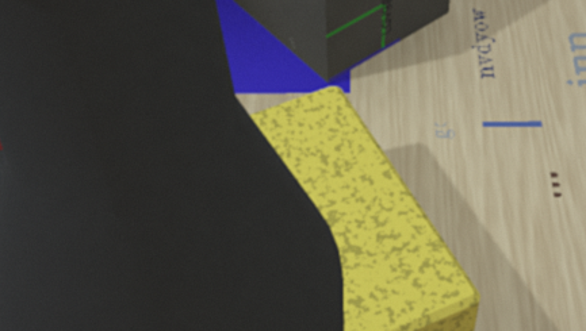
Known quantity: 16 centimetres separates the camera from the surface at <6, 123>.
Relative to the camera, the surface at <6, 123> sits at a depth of 16 centimetres.
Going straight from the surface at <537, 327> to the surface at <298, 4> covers 18.9 centimetres.
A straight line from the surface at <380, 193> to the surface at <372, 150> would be 2.2 centimetres long.
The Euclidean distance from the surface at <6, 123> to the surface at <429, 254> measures 23.4 centimetres.
